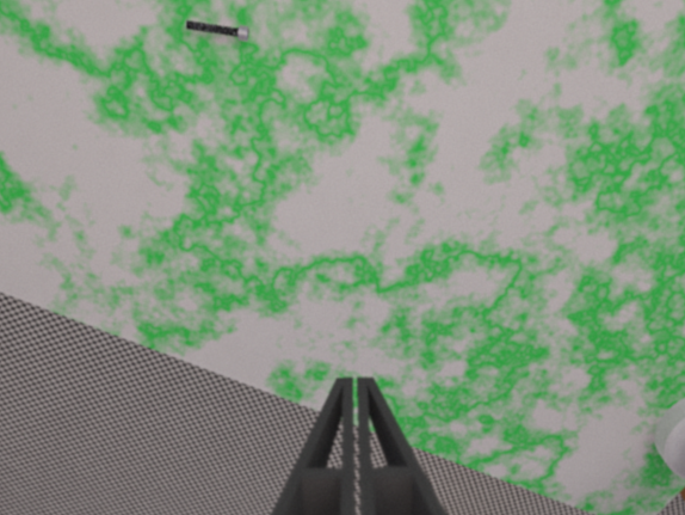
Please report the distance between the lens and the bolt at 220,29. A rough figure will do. 35 centimeters
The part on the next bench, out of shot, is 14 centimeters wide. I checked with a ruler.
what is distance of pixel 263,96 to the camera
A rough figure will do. 38 centimeters
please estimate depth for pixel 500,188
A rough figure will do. 40 centimeters
